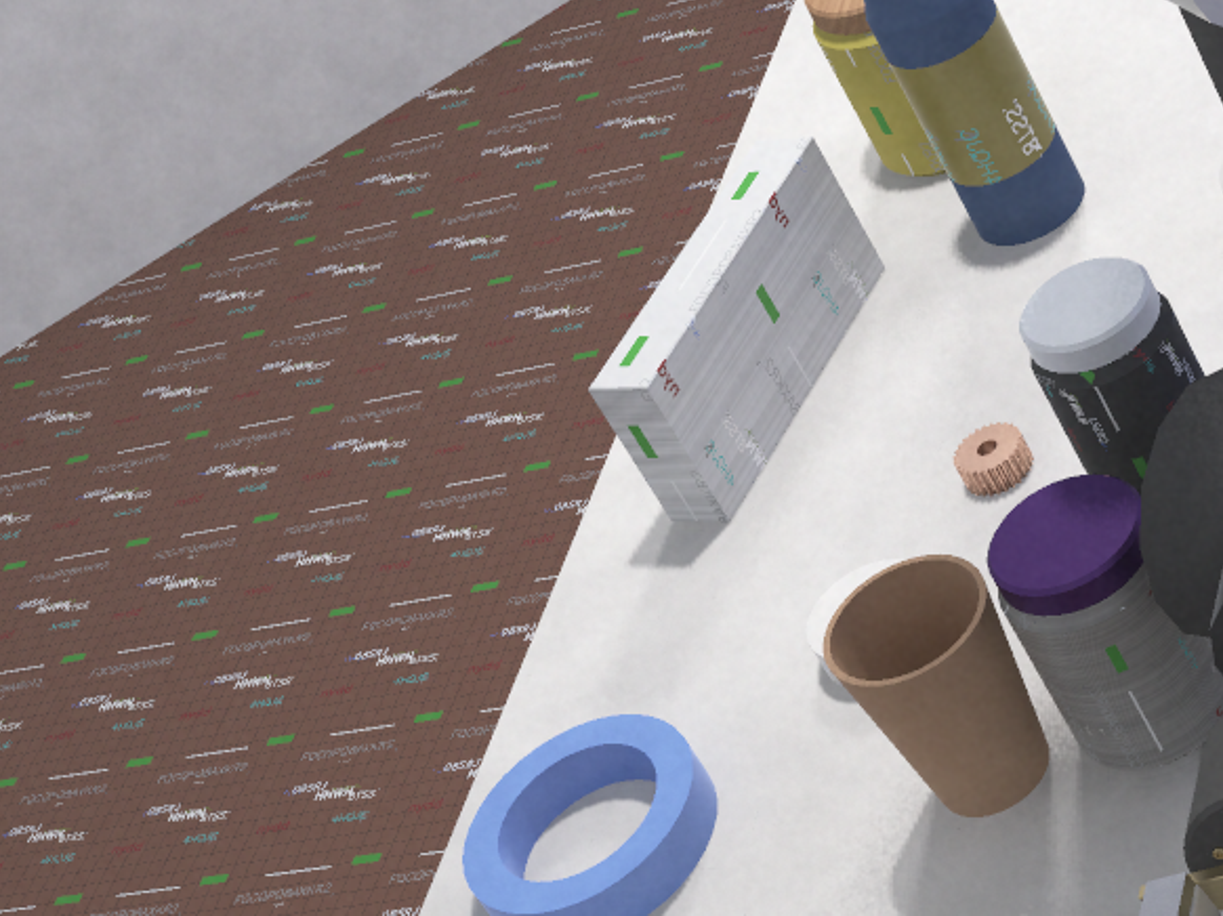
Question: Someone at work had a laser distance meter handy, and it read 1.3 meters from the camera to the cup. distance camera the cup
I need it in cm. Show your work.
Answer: Depth = 130.0 cm (as stated)
Answer: 130.0 cm
